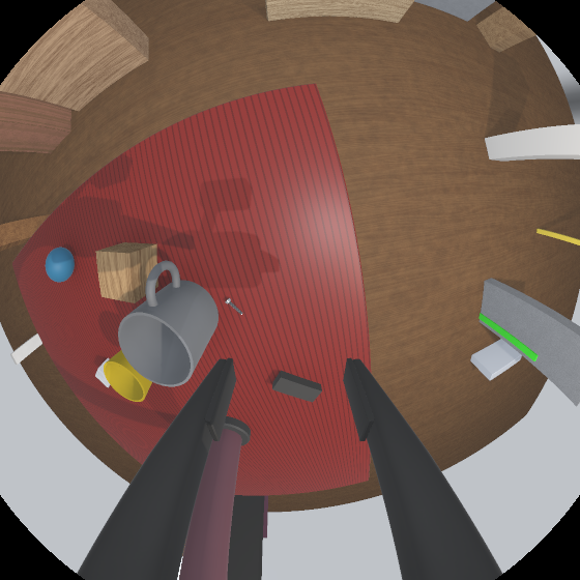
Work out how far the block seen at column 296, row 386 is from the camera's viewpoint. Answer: 30.6 cm
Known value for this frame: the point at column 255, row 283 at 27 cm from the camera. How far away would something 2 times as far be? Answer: 54 cm
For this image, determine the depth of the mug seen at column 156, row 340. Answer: 25.3 cm
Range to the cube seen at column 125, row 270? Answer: 19.9 cm
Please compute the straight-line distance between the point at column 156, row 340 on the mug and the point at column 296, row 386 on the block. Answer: 21.1 cm
